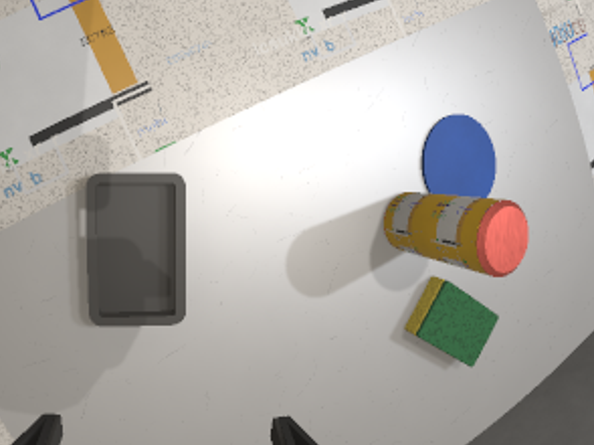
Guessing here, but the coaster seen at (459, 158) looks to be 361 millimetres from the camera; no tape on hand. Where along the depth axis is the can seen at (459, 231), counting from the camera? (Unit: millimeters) 336
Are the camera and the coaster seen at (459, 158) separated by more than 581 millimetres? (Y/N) N
